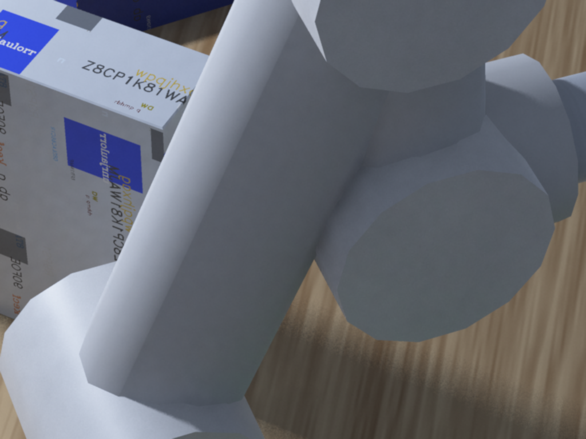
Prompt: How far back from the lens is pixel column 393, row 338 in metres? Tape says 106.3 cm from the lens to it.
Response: 1.063 m

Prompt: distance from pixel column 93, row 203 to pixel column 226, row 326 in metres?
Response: 0.182 m

